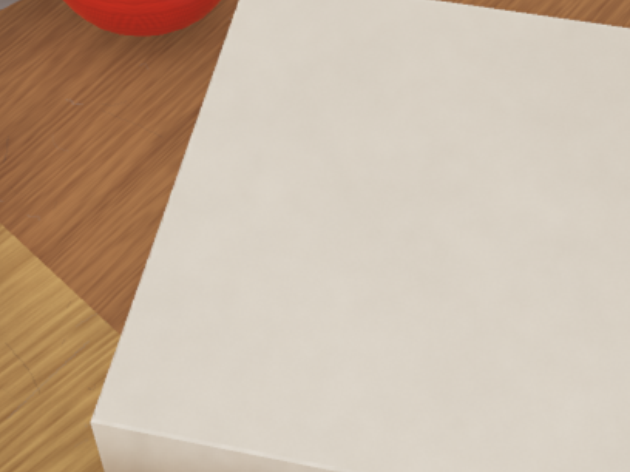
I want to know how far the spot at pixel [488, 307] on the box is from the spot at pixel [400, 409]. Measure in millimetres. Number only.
39
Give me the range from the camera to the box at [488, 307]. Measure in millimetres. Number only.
346
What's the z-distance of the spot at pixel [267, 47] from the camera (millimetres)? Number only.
402
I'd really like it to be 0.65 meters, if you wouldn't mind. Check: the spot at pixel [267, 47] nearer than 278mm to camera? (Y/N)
N
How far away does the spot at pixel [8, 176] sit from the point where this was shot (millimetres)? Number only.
443
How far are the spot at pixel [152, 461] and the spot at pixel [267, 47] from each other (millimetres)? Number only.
137
